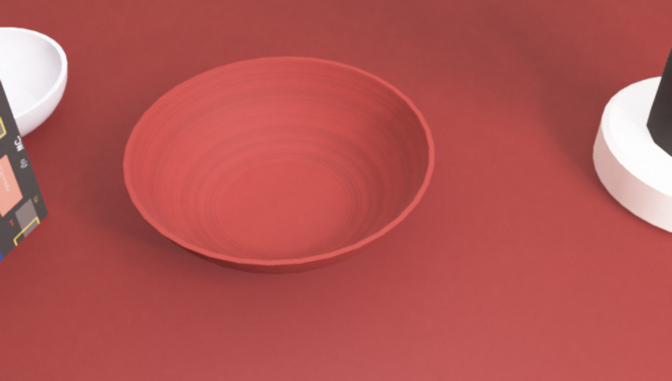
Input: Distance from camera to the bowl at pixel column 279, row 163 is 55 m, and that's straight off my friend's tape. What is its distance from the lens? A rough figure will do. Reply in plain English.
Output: I think there's been a mix-up: it looks like 55 cm, not 55 m.
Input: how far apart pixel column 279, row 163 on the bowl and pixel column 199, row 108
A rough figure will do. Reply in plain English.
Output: approx 6 cm
